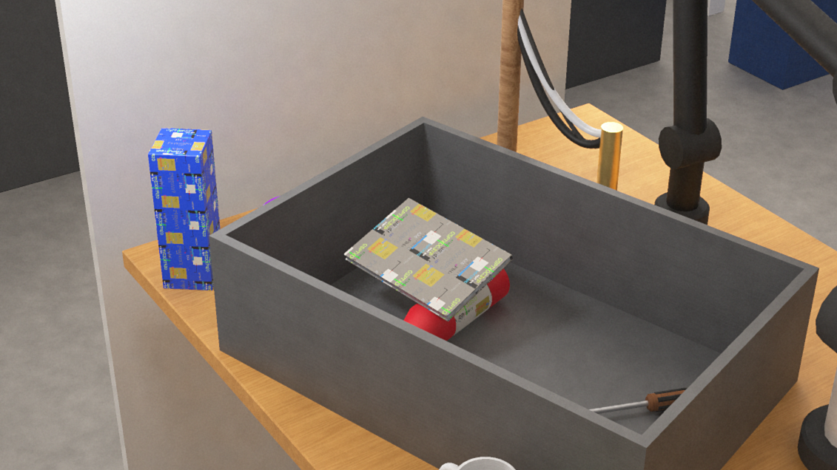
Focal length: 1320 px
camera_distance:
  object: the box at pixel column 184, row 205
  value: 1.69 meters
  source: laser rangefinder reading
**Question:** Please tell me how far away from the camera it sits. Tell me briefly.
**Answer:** The range from the camera to the box at pixel column 184, row 205 is 1.69 meters.

